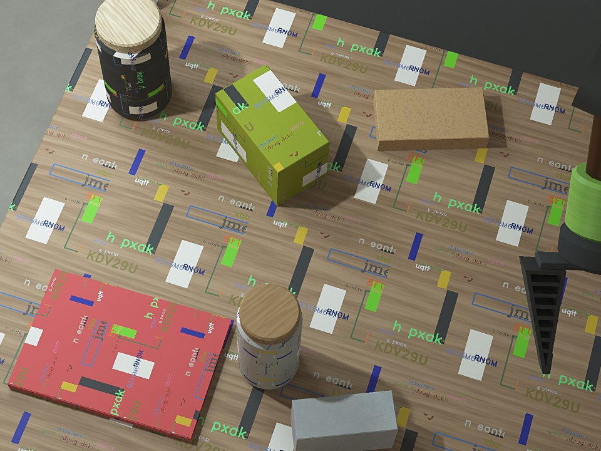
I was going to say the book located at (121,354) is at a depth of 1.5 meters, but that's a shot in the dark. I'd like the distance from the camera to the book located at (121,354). 1.33 meters
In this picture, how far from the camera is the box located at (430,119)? 1.46 meters
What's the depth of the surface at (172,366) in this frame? 1.33 meters
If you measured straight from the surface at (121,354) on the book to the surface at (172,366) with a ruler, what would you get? 0.06 meters
